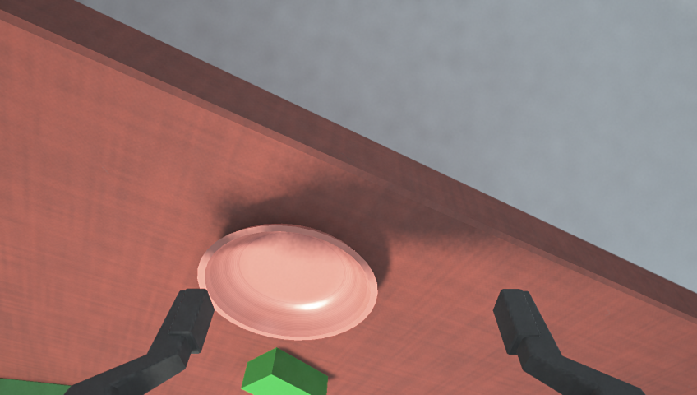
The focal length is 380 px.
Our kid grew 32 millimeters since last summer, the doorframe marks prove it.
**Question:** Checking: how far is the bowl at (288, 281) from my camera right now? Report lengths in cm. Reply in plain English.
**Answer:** It's 17.9 centimeters away.

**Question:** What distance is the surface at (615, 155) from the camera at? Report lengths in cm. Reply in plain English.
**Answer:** Depth: 92.7 centimeters.

